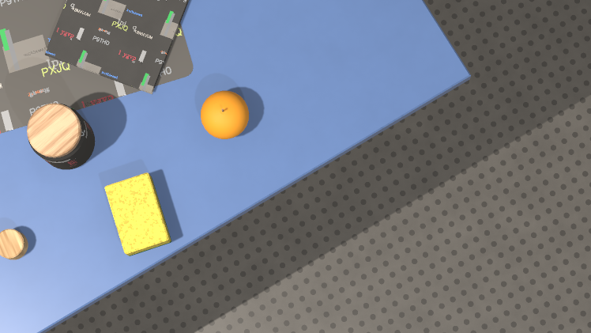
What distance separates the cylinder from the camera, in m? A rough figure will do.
2.2 metres.
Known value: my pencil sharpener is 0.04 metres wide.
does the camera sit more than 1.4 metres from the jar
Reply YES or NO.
YES
